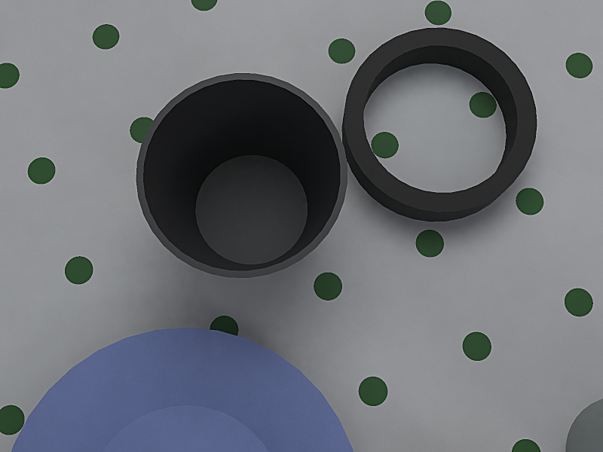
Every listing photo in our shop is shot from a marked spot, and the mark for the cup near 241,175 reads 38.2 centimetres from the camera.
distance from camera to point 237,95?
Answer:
It's 33.5 centimetres away.
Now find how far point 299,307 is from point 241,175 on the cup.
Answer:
6.5 centimetres
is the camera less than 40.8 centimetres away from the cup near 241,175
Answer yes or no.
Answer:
yes
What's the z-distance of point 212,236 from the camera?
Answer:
37.7 centimetres.
